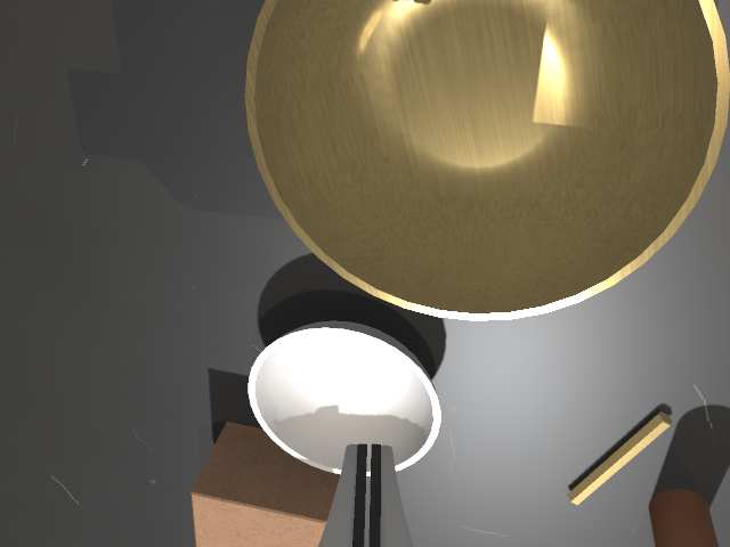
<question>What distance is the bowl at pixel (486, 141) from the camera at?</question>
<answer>23.9 cm</answer>
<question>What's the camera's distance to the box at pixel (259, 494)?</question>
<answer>30.9 cm</answer>
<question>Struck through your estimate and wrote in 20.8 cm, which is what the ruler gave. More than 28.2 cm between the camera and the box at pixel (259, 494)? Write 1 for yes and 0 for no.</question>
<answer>0</answer>
